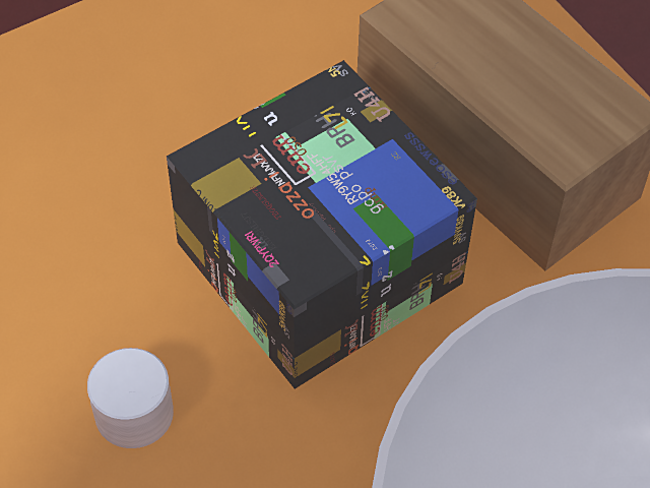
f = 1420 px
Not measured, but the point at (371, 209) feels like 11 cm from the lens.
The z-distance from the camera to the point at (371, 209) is 48 cm.
